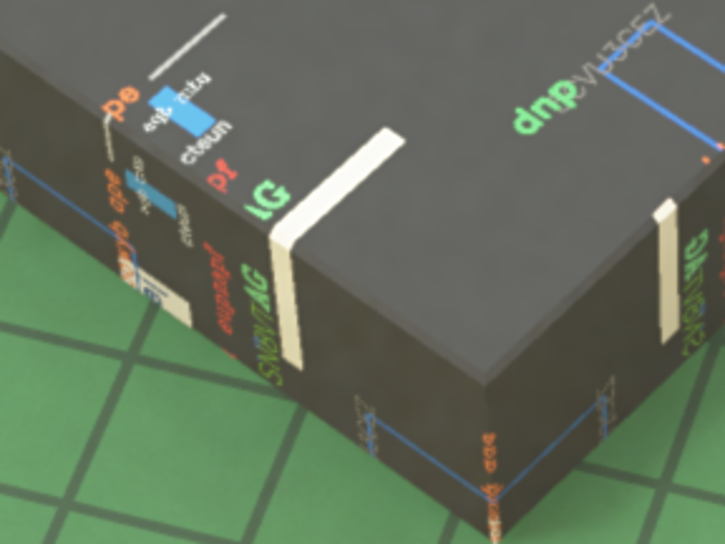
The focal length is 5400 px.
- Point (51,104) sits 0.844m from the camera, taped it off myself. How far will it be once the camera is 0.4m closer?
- 0.444m.
